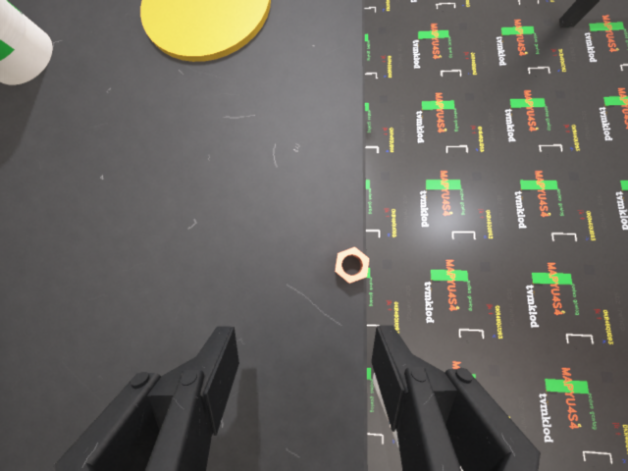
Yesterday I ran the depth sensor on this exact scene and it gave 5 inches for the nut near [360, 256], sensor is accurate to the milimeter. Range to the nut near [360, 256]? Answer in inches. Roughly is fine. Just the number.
5
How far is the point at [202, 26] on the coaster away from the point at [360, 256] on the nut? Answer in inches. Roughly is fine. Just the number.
8
